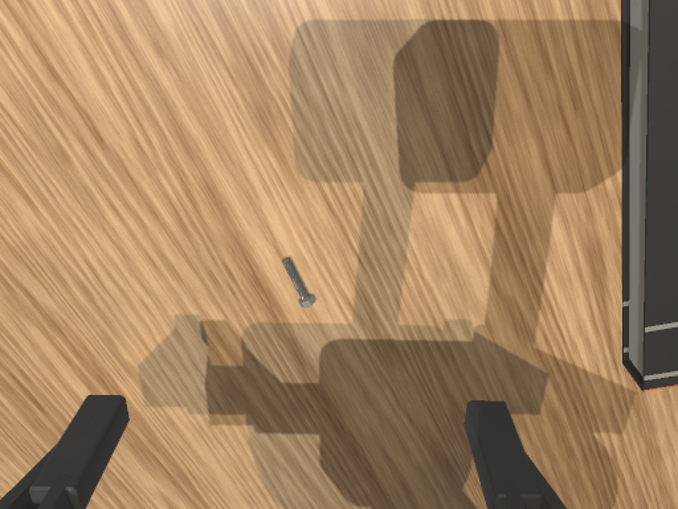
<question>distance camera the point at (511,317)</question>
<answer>19.9 cm</answer>
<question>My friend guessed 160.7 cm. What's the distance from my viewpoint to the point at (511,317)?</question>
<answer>19.9 cm</answer>
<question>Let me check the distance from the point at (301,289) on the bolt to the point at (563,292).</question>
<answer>9.1 cm</answer>
